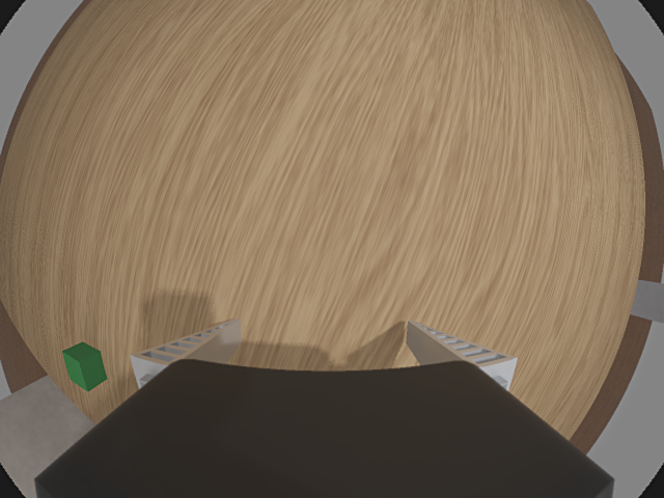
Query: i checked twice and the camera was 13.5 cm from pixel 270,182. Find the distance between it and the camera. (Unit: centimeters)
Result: The depth is 13.5 cm.
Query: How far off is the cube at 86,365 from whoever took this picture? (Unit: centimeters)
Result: 11.5 cm.
